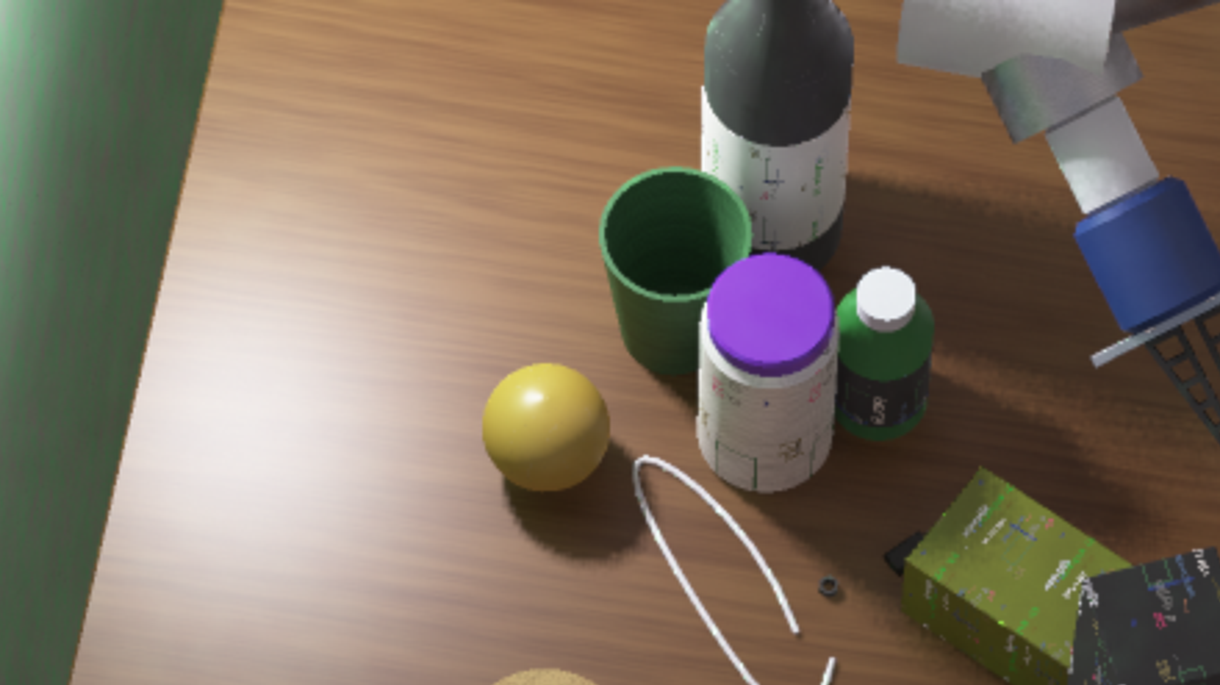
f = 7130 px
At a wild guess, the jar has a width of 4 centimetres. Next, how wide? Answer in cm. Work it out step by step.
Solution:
Depth ≈ 362.9 cm
Edges: (700, 373), (835, 373)
Apparent span = 835 − 700 = 135 px
True span = depth × apparent span / focal length = 362.9 × 135 / 7130 = 6.9 cm
